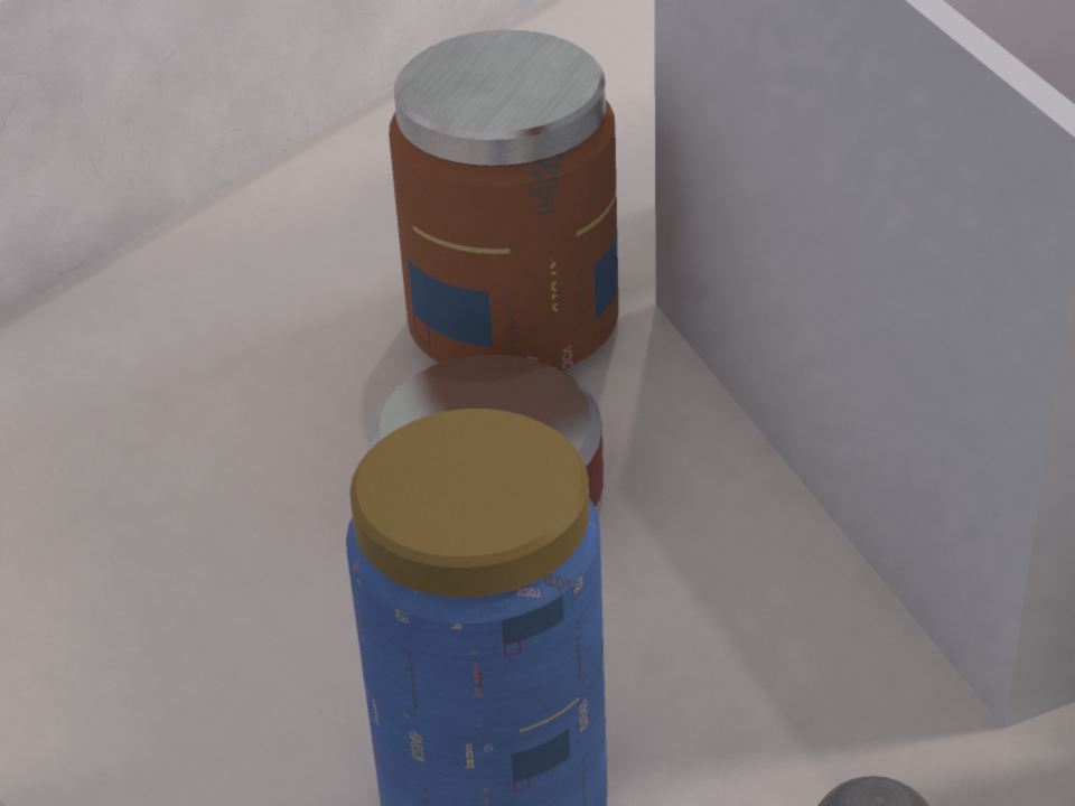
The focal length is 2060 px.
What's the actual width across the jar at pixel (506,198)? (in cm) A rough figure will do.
8 cm
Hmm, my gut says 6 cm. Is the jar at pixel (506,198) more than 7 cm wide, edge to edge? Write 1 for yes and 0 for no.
1
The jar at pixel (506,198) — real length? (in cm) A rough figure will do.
13 cm
